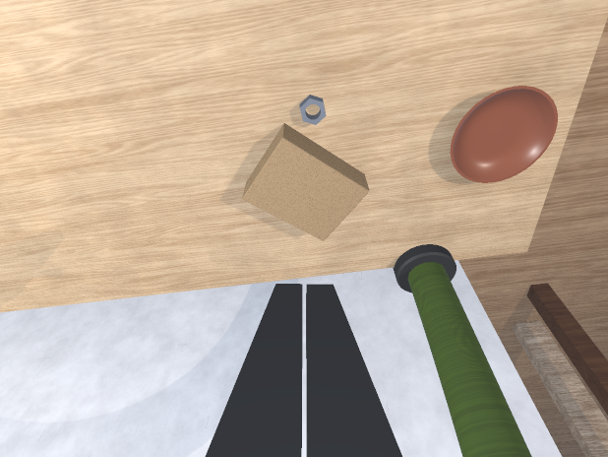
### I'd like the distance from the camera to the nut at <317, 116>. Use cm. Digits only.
36.8

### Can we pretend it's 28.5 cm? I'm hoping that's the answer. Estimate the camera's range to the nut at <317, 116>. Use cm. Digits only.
36.8

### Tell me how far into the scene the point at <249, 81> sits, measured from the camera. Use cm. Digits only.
35.4

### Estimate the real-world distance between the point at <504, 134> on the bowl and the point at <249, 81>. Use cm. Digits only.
29.5

